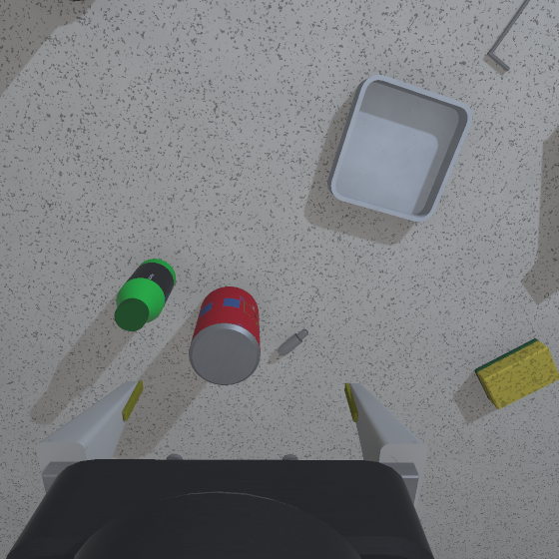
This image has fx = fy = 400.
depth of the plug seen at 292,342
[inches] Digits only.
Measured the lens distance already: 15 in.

15

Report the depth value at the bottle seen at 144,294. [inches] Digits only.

11.6

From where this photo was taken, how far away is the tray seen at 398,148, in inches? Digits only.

13.1

